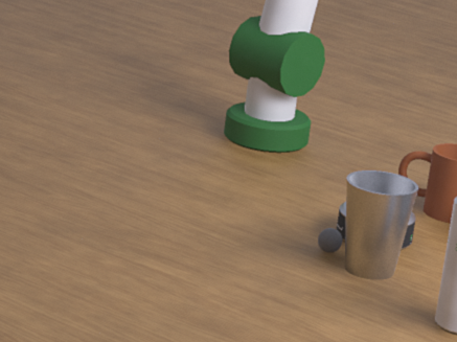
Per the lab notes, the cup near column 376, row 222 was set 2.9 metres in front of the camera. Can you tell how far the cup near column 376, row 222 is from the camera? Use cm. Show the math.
Distance from the camera ≈ 290.0 cm, as given
There's nothing to calculate: the depth is 290.0 cm.
